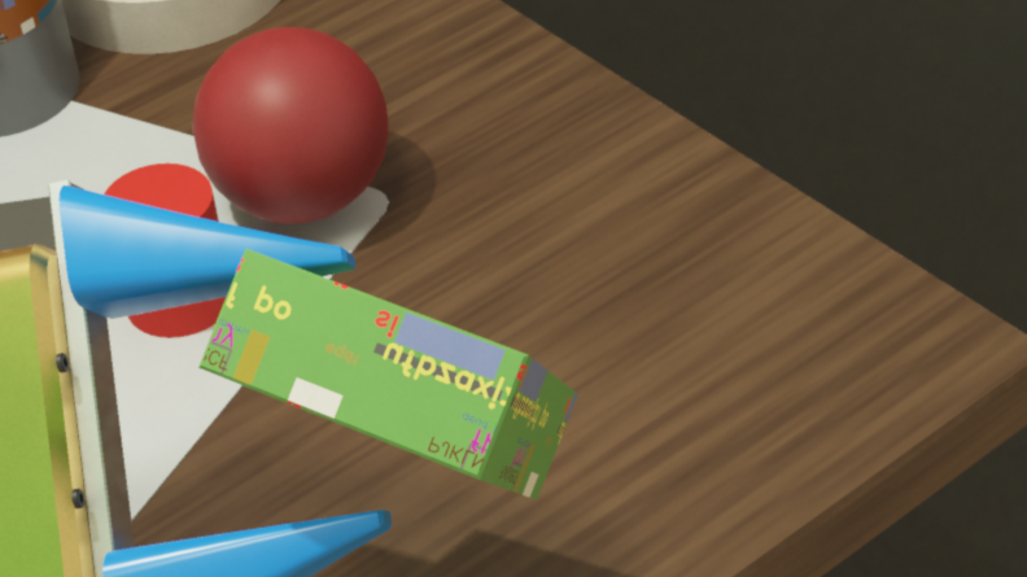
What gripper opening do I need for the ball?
Approx. 65 mm
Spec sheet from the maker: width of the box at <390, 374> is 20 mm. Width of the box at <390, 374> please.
20 mm
